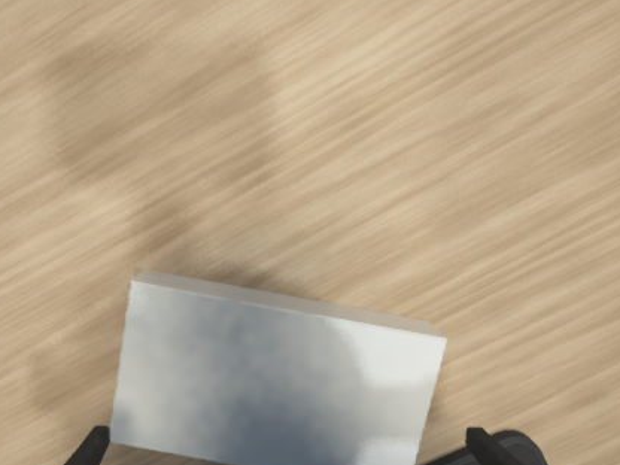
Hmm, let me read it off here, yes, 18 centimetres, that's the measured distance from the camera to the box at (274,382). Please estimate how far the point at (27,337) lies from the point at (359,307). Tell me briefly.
13.4 centimetres
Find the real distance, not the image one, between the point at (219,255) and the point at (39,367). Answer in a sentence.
I get 8.8 centimetres.
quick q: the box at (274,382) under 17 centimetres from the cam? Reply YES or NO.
NO
